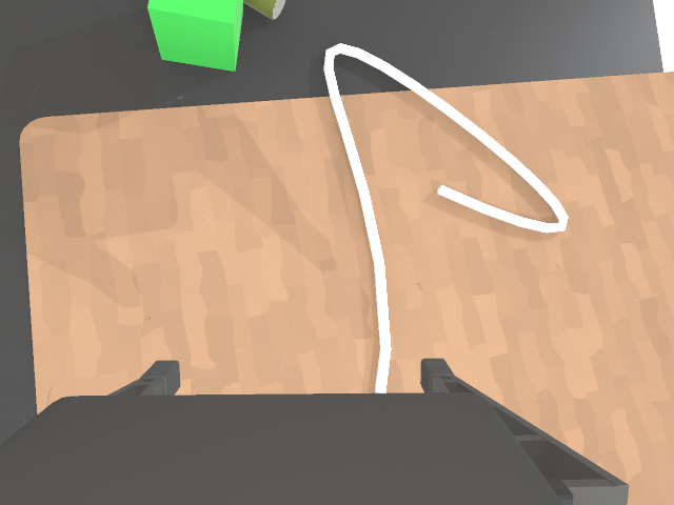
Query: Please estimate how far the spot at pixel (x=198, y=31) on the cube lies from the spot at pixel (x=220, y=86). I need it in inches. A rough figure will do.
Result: about 1 in
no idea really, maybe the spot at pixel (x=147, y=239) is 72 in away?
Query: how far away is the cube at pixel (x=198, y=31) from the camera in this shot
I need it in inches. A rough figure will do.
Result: about 8 in
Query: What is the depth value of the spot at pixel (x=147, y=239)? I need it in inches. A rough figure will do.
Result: about 8 in
